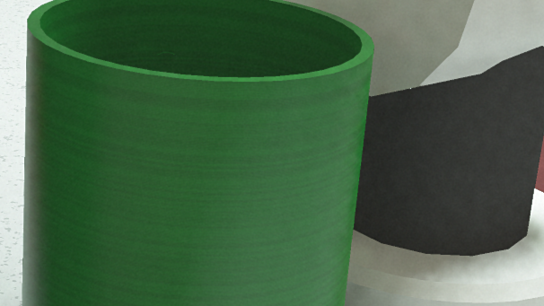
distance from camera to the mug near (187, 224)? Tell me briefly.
27.6 centimetres, roughly.
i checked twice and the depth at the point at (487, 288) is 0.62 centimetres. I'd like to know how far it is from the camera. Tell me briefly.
0.62 centimetres can't be right. It looks like about 35.8 centimetres.
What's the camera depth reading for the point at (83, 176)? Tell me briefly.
The point at (83, 176) sits about 28 centimetres away.
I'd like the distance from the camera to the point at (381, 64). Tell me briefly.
I'd estimate 34.7 centimetres.
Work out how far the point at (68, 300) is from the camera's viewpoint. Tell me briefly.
That's 29.3 centimetres.
